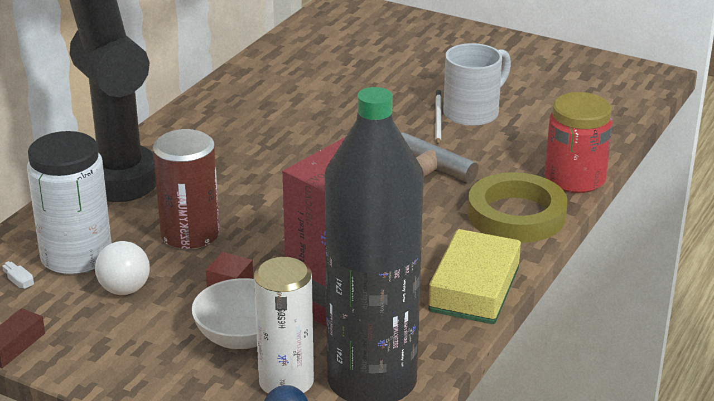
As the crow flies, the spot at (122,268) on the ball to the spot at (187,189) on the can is 0.12 m.
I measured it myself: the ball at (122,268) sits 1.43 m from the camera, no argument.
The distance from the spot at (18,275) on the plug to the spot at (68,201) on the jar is 0.11 m.
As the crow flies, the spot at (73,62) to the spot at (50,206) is 0.21 m.
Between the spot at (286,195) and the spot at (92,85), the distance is 0.32 m.
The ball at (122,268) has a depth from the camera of 1.43 m.
